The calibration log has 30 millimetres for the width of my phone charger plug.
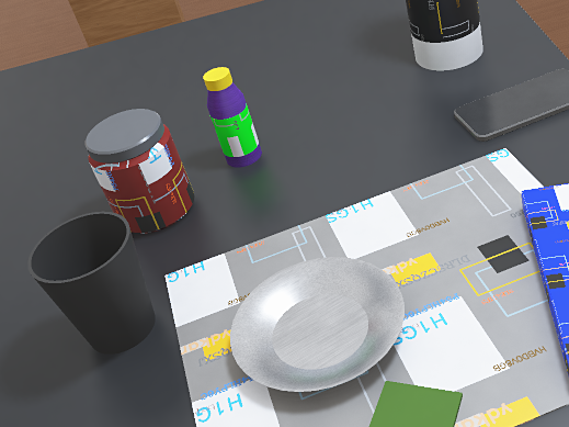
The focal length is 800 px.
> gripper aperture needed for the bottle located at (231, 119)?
42 millimetres
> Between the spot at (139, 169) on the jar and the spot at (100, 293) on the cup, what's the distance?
175 millimetres
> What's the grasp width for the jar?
87 millimetres
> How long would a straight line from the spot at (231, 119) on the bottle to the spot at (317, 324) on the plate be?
293 millimetres
